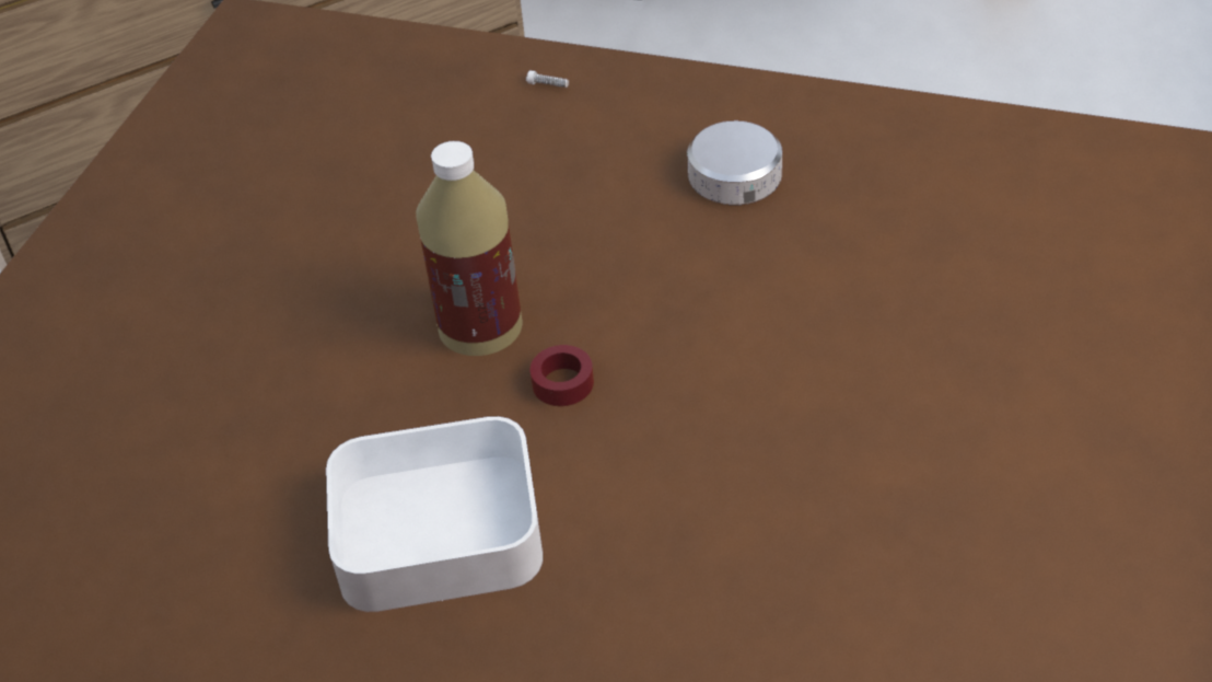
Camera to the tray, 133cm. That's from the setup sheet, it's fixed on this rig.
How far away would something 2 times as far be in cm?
266
